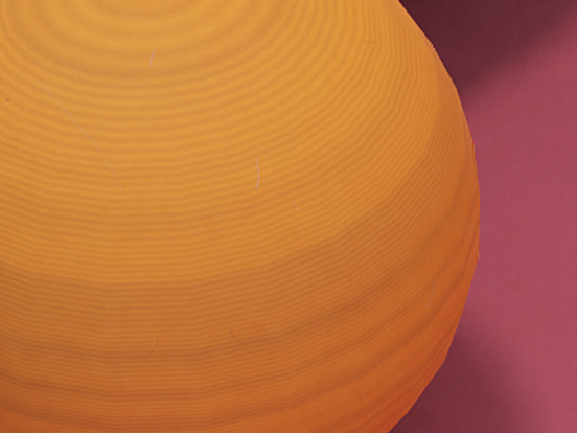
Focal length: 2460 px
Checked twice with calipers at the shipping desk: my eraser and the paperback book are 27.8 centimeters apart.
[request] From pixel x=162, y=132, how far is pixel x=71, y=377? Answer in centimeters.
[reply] About 3 centimeters.
